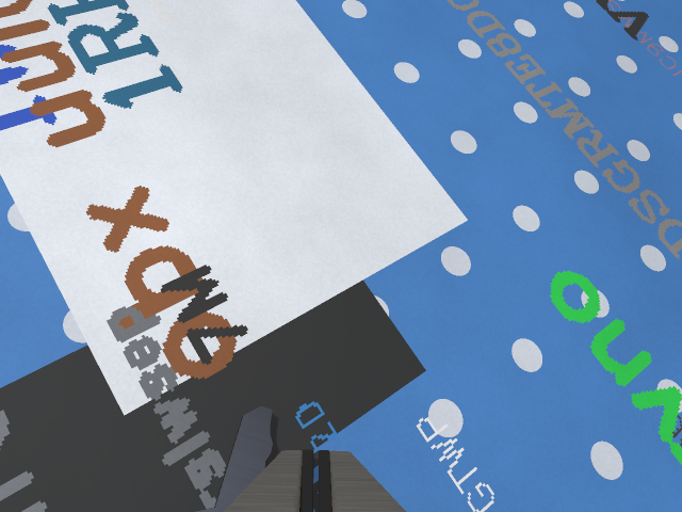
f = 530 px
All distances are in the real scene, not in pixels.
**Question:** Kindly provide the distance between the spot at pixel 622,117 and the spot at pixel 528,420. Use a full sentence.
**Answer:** The vector from the spot at pixel 622,117 to the spot at pixel 528,420 has a length of 125 mm.

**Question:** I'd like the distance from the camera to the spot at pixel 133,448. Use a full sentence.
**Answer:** The scene depth at the spot at pixel 133,448 is 107 mm.

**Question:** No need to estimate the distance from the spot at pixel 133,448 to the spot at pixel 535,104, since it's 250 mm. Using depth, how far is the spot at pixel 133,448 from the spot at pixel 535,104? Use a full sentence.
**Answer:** Between the spot at pixel 133,448 and the spot at pixel 535,104, the distance is 250 mm.

